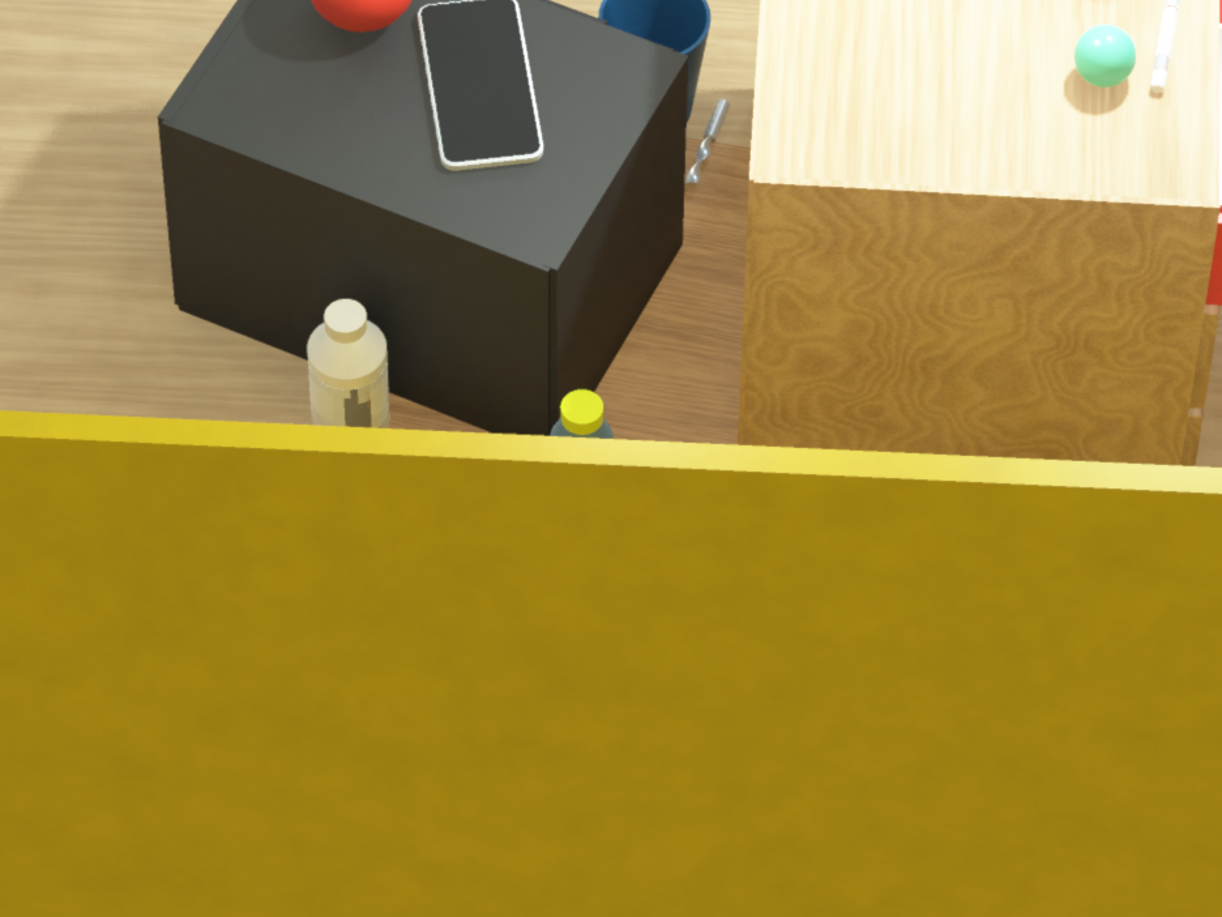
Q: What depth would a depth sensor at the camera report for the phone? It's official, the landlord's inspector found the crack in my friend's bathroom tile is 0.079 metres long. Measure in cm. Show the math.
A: Physical size ≈ 7.2 cm
Endpoints: (429, 91), (528, 75)
Size in the image = √((528 - 429)² + (91 - 75)²) = 100 px
Focal length ≈ 5550 px
Depth = focal length × physical size / size in the image = 5550 × 7.2 / 100 = 399.6 cm
